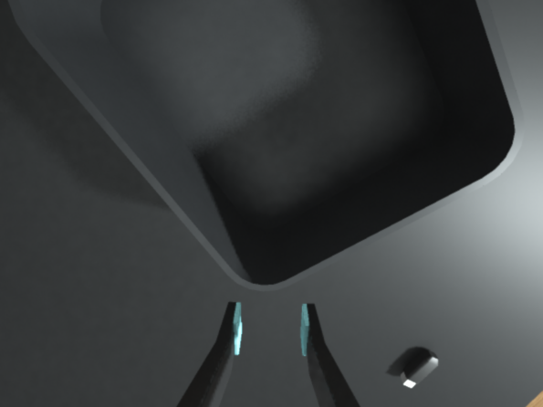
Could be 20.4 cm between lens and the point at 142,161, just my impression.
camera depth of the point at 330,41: 24.6 cm.
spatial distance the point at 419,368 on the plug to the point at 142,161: 37.7 cm.
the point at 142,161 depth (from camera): 19.8 cm.
